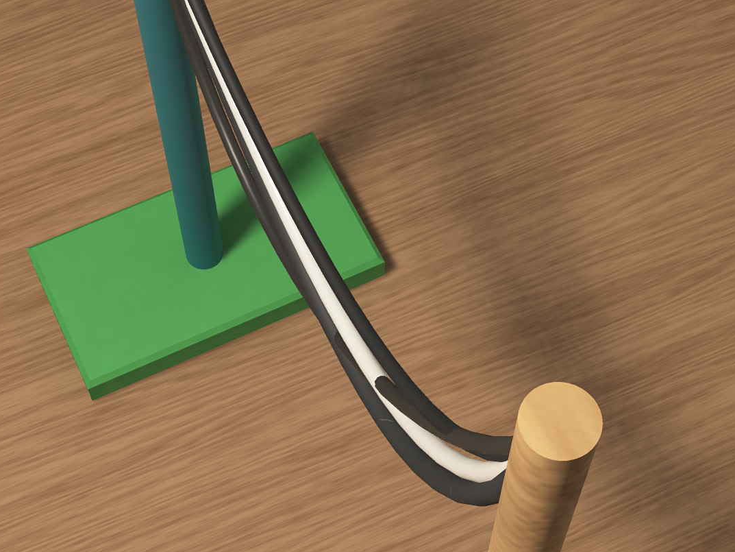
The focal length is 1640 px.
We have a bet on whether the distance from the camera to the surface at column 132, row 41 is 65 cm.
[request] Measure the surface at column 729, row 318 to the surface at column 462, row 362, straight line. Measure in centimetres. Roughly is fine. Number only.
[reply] 11
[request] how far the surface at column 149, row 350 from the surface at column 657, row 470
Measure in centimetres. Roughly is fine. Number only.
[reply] 20
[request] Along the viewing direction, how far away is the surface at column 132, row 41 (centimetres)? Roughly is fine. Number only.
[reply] 71
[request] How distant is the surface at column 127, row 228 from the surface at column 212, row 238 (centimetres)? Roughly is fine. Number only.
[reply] 5
